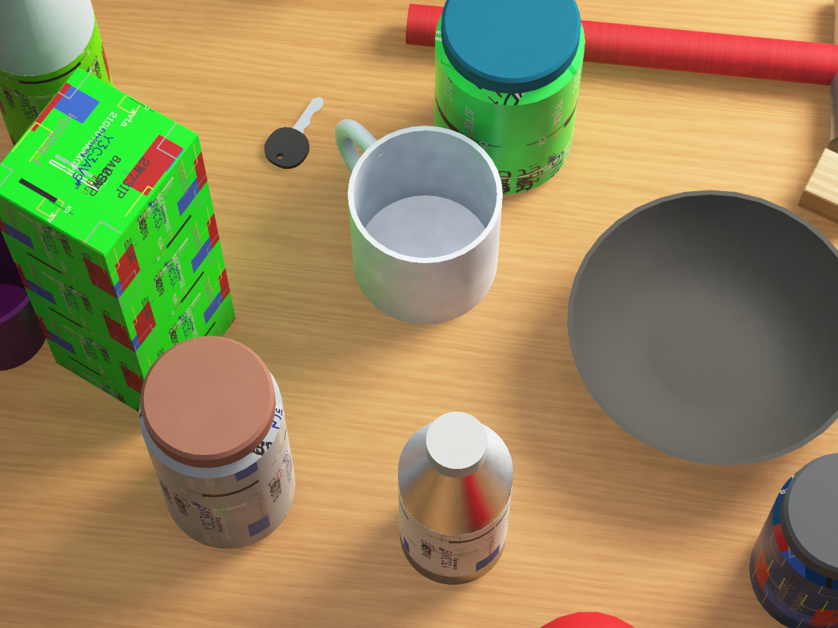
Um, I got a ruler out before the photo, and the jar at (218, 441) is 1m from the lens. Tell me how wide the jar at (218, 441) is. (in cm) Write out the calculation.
Depth = 100.0 cm (given)
Endpoints: (152, 461), (285, 423)
Size in pixels = √((285 - 152)² + (461 - 423)²) = 138 px
Focal length ≈ 2060 px
Actual size = depth × size in pixels / focal length = 100.0 × 138 / 2060 = 6.7 cm
